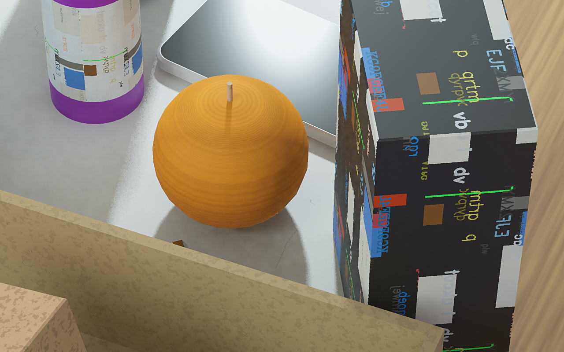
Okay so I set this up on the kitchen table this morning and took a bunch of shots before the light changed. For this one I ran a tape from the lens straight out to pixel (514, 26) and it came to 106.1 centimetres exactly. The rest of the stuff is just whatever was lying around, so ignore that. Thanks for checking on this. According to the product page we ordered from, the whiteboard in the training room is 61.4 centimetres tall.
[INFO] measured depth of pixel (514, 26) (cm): 106.1
